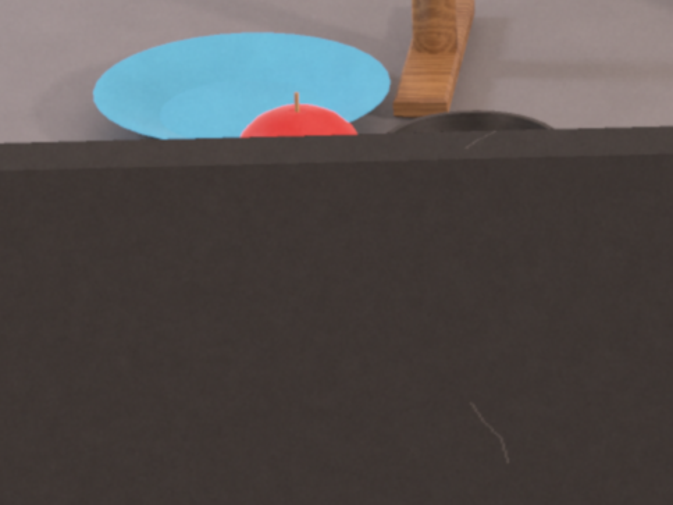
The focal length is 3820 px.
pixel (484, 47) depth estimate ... 220.5 centimetres
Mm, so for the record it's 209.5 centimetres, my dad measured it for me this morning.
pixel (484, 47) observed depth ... 209.5 centimetres
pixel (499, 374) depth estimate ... 103.9 centimetres
